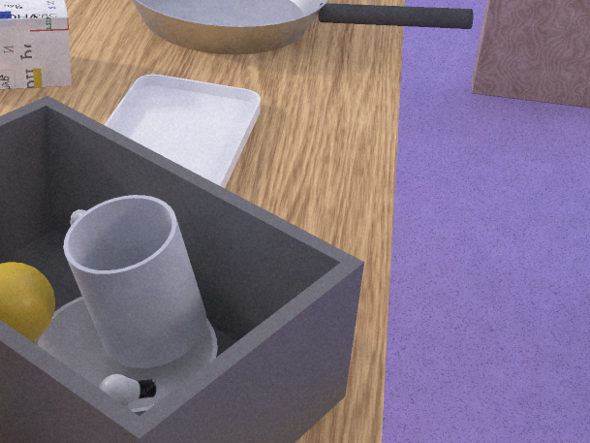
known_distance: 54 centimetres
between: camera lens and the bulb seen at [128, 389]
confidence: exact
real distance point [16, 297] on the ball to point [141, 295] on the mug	6.8 centimetres
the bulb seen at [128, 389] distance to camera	54 centimetres
